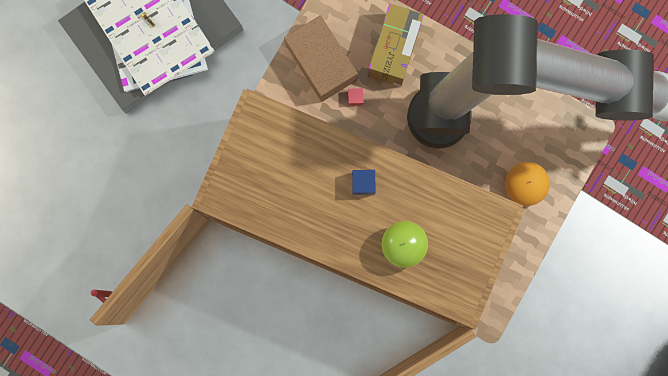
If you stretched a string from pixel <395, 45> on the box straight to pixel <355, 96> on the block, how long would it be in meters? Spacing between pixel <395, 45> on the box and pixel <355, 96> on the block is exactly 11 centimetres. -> It's 0.11 m.
